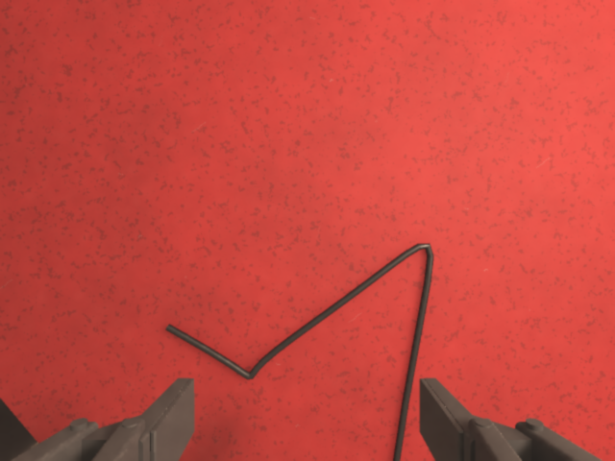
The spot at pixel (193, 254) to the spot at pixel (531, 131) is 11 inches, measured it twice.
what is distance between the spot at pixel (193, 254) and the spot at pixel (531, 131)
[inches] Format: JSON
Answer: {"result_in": 11}
